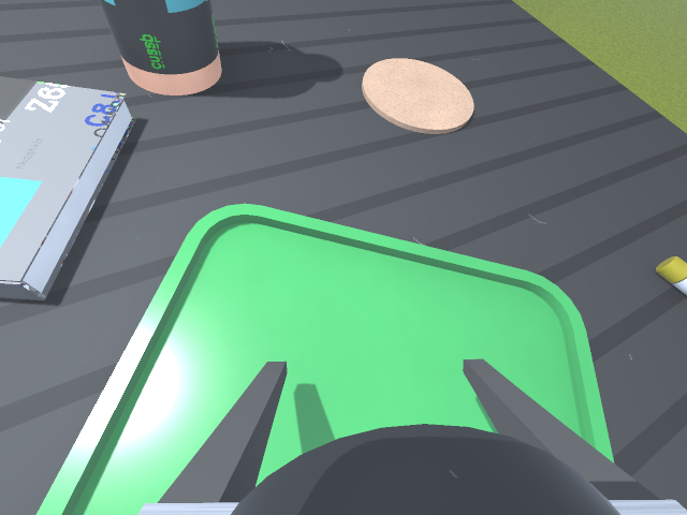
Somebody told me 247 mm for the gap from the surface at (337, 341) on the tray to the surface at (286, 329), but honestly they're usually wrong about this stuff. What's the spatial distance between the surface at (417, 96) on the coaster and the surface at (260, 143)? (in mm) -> 135 mm.
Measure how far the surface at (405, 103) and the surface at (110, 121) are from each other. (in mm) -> 198 mm.
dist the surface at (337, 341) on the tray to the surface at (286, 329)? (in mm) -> 25 mm.
